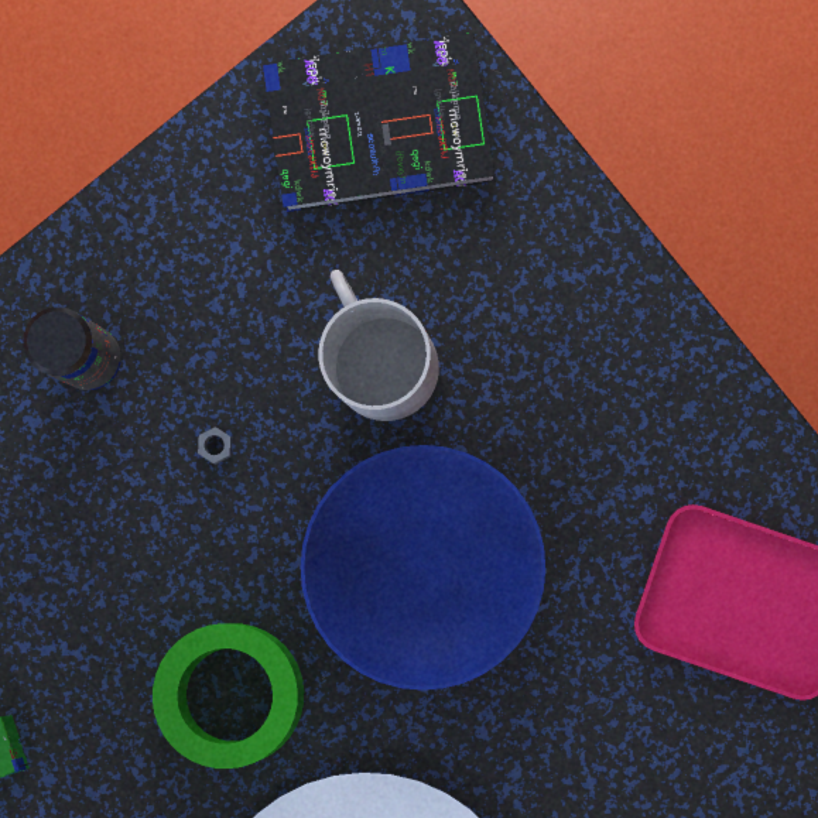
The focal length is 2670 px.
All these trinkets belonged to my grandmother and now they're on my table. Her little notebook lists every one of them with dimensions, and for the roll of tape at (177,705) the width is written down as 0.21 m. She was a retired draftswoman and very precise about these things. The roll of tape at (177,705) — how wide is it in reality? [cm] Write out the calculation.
Real size = 21.0 cm (your figure)
No estimate is needed, so the answer is 21.0 cm.
